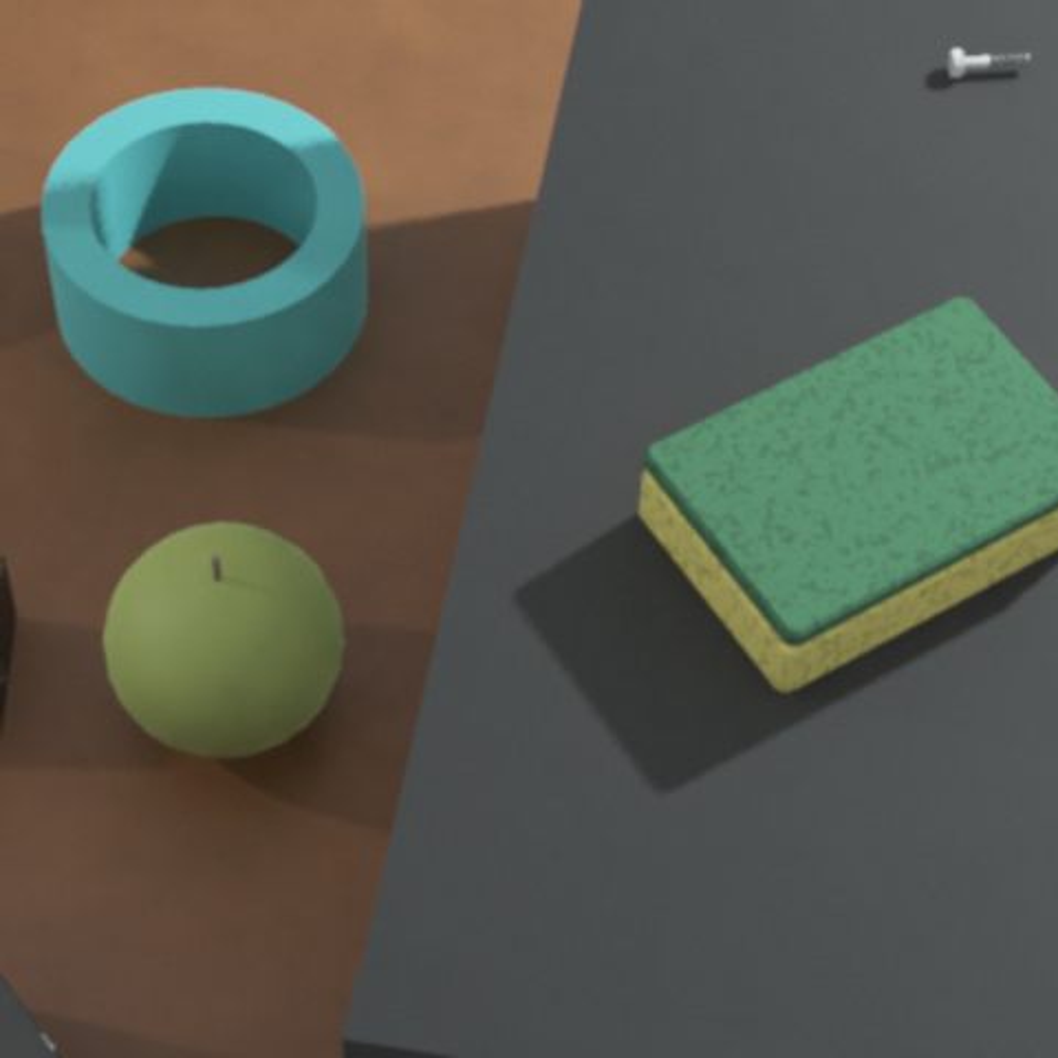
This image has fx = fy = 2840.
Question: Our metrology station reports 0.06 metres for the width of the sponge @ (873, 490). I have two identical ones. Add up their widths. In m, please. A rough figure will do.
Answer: 0.12

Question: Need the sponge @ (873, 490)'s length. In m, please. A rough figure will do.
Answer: 0.09

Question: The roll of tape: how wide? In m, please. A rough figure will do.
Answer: 0.1

